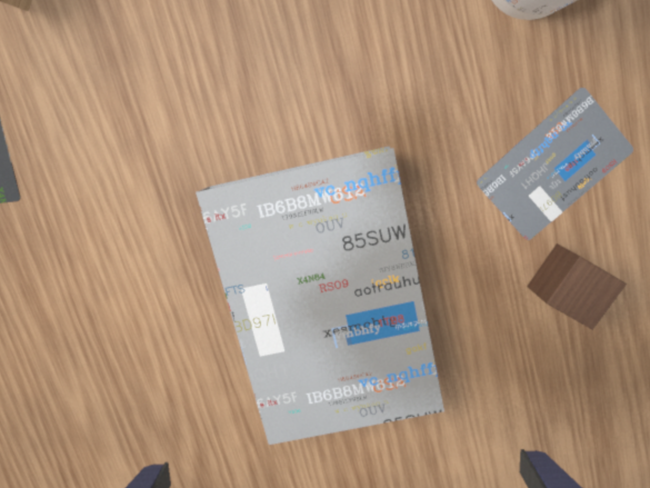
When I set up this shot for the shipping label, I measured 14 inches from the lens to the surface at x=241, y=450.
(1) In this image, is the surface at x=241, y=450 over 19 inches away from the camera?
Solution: Nope.
